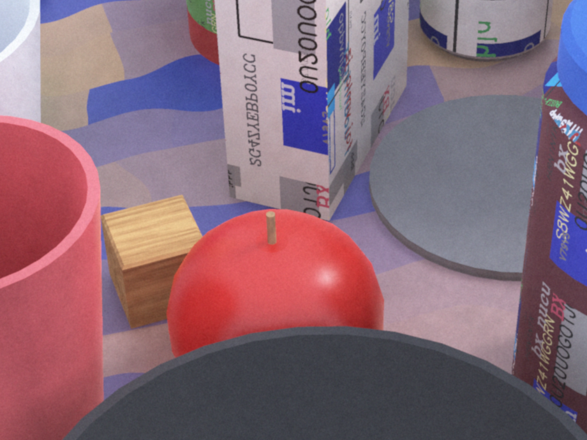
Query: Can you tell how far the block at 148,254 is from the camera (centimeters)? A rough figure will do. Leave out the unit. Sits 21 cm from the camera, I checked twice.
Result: 21
